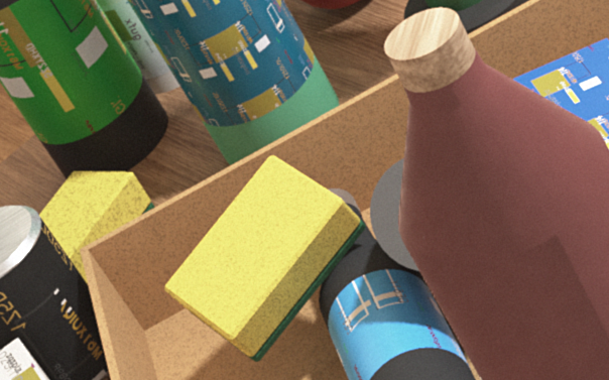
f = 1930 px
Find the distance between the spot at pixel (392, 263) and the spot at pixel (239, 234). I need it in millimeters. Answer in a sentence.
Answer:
In the real scene, the spot at pixel (392, 263) and the spot at pixel (239, 234) are separated by 86 mm, point to point.
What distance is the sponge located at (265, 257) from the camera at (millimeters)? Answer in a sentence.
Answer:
The range from the camera to the sponge located at (265, 257) is 1051 mm.
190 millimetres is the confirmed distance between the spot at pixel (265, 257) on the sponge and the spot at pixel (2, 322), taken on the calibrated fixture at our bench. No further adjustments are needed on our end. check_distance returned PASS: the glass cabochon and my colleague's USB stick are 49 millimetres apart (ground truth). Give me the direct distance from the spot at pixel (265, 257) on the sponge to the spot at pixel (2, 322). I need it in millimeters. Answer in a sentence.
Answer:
Measured in 3D, the distance from the spot at pixel (265, 257) on the sponge to the spot at pixel (2, 322) is 190 mm.
